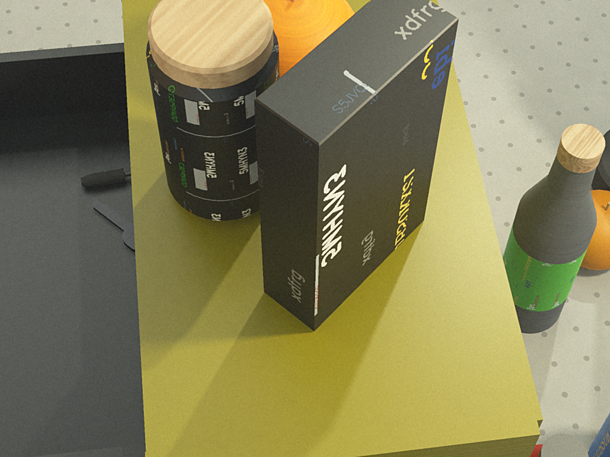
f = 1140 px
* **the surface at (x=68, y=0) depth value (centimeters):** 116
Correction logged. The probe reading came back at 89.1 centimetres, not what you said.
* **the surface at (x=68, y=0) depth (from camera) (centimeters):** 89.1
